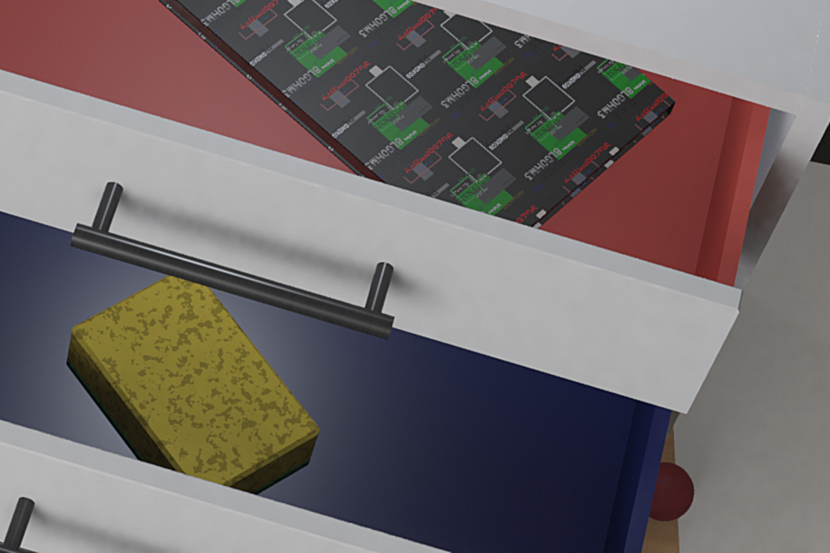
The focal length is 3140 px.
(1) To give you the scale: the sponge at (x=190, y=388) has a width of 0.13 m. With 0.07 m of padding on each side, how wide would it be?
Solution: 0.27 m.
